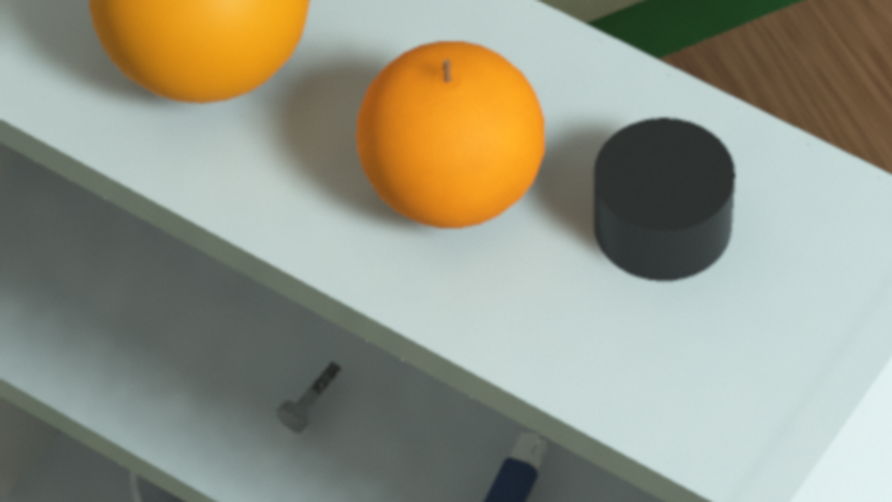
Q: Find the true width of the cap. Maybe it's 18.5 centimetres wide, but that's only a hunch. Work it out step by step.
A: Distance from the camera ≈ 114.1 cm
Edge pixels: (593, 199), (733, 199)
Span in the image = 733 − 593 = 140 px
Focal length ≈ 3220 px
True span = distance from the camera × span in the image ÷ focal length = 114.1 × 140 ÷ 3220 = 5.0 cm
